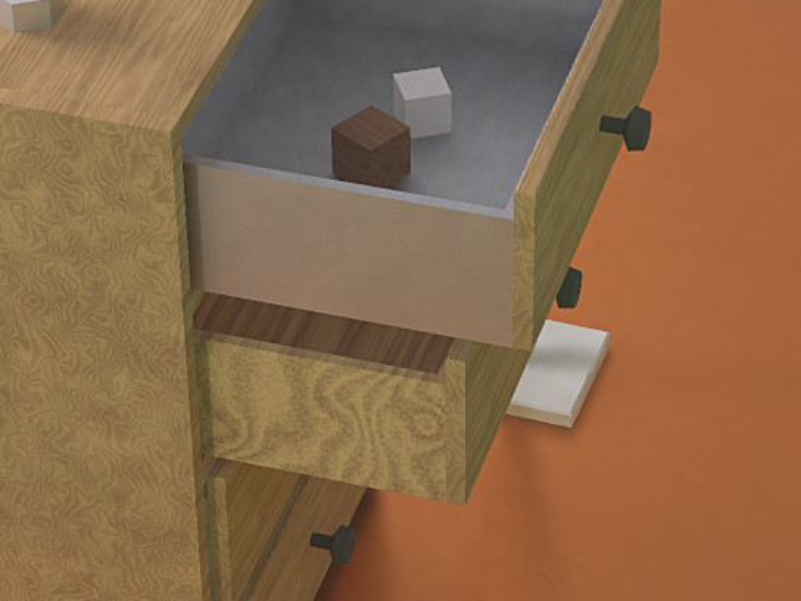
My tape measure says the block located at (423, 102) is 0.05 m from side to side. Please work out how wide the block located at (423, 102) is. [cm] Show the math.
Physical span ≈ 5.0 cm (given)
So the width is 5.0 cm.
